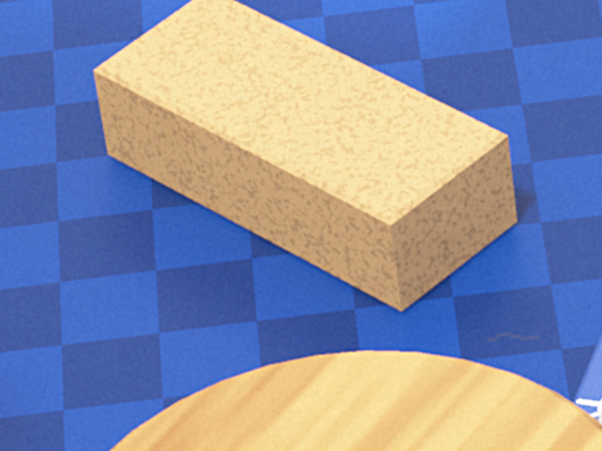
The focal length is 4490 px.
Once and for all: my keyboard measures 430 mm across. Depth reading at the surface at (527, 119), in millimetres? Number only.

802

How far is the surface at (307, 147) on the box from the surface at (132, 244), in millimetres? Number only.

39

